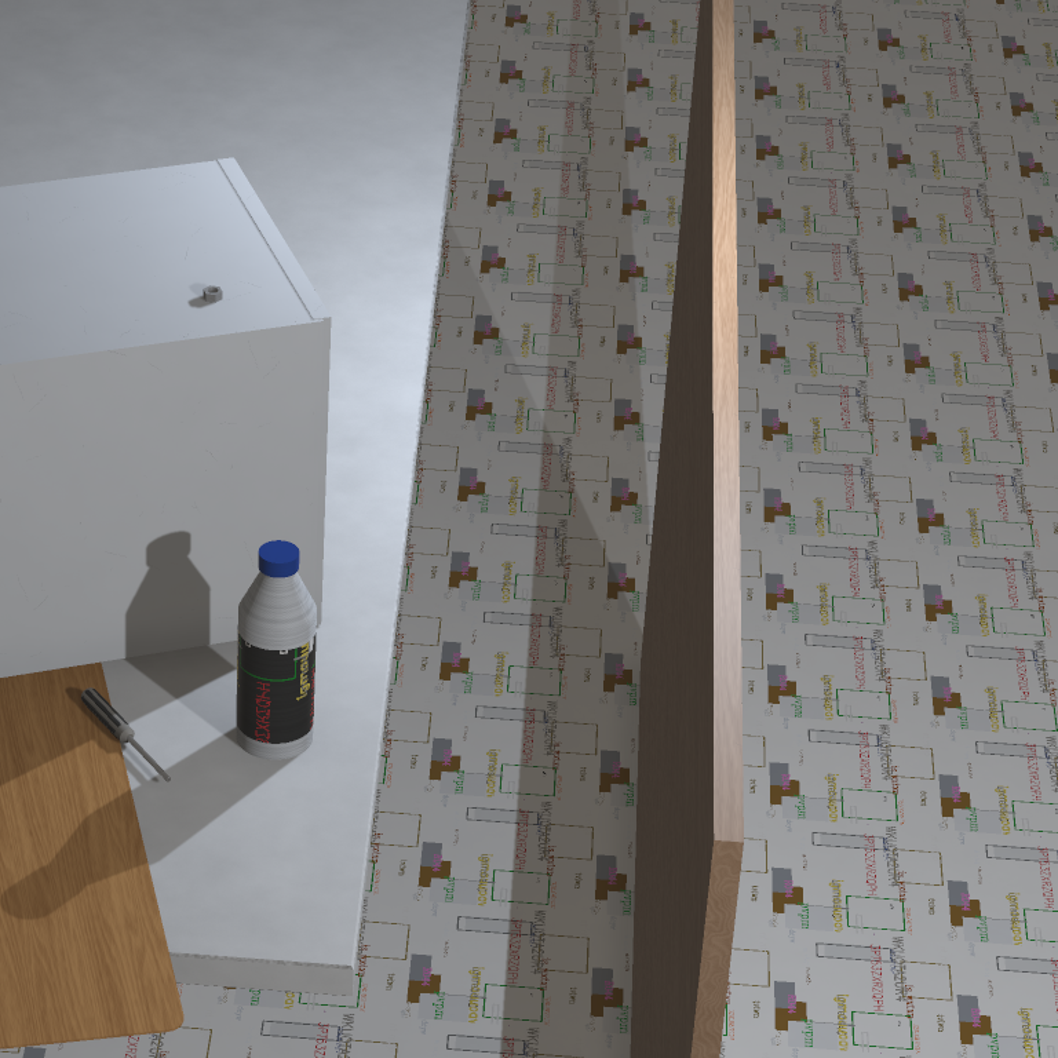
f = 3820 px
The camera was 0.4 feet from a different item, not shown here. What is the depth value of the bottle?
About 9.2 feet.

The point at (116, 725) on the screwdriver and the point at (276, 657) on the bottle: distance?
It comes to 0.5 feet.

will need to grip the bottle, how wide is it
About 0.2 feet across.

